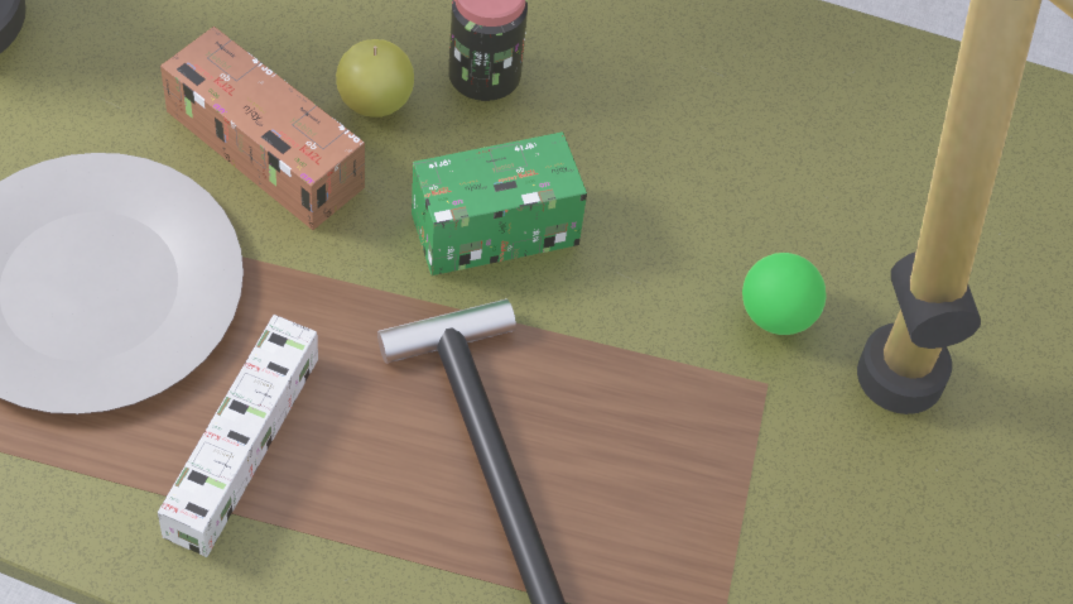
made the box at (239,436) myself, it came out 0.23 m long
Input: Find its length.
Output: 0.23 m.
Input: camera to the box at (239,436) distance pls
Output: 1.68 m.
